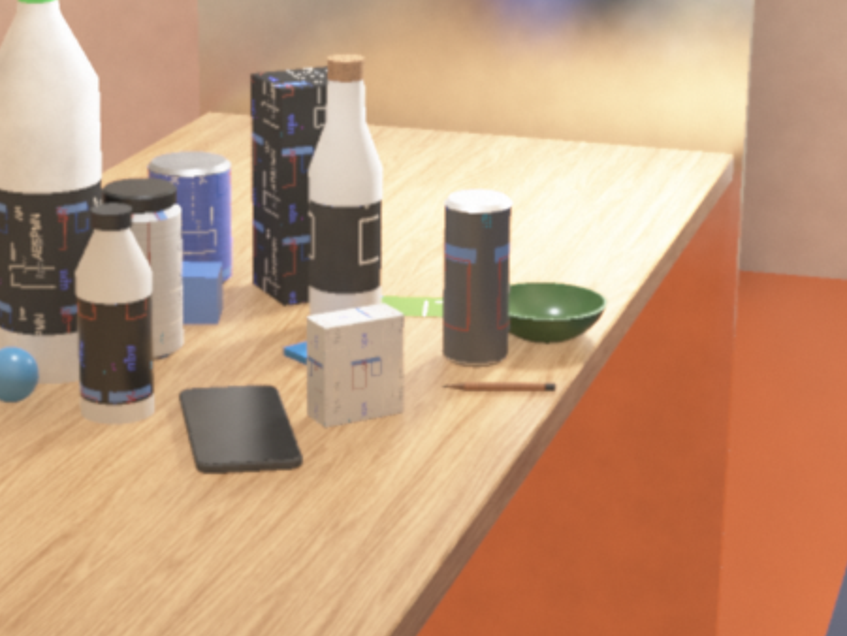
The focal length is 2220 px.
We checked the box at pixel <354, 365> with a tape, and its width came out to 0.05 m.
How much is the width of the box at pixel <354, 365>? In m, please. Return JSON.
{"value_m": 0.05}
